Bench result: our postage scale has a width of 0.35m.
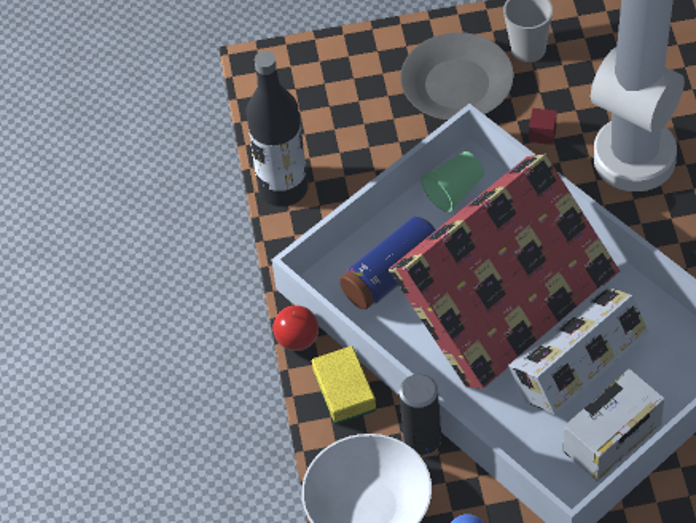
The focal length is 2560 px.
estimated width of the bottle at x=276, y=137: 0.07m
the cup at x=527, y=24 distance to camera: 3.99m
